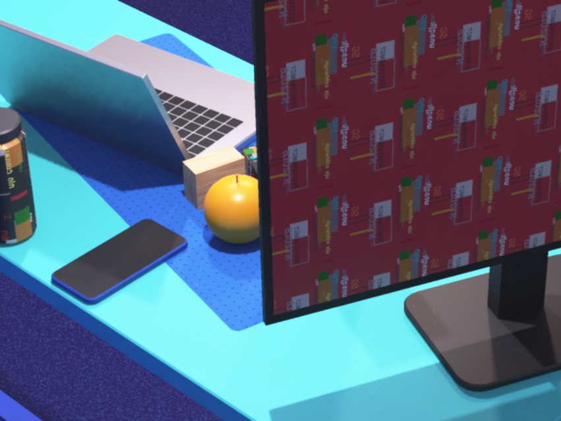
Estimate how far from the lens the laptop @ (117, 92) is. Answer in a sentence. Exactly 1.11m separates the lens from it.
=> It's 1.11m.
